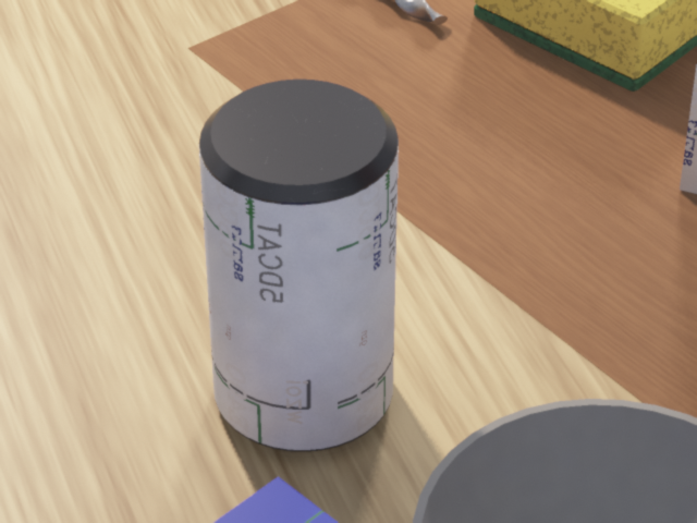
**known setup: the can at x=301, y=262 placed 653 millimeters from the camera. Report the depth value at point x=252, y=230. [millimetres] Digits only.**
649

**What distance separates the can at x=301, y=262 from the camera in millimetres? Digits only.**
653

